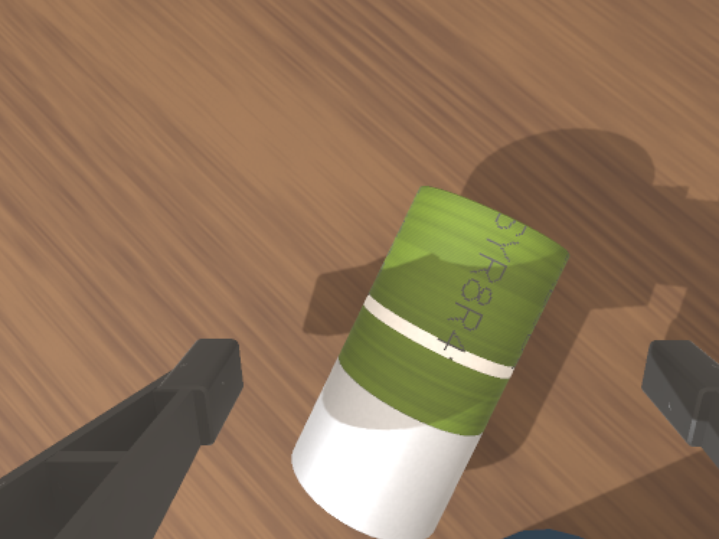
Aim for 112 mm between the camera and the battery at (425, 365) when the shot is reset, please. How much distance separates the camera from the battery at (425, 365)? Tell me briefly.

Along the camera's viewing axis, the battery at (425, 365) is 83 mm out.

